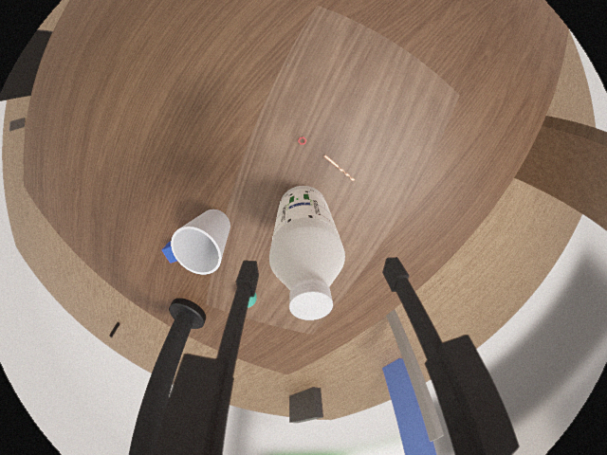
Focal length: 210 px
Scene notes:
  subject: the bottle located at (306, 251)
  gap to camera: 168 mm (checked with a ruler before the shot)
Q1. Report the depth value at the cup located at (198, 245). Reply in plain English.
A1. 299 mm.

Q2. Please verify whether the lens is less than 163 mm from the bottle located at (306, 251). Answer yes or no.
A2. no

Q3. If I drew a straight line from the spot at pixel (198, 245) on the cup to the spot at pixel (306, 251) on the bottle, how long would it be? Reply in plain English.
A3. Straight line: 215 mm.

